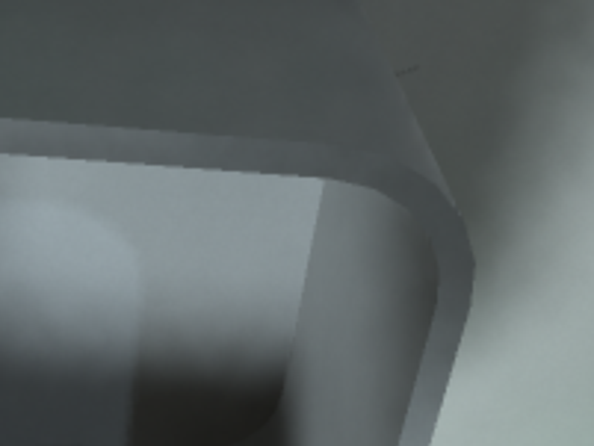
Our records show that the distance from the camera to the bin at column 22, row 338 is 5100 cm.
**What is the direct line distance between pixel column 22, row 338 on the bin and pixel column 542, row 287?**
Just about 9.1 cm.

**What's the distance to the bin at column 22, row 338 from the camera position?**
About 20.3 cm, going by the photo. Is 5100 cm a typo?

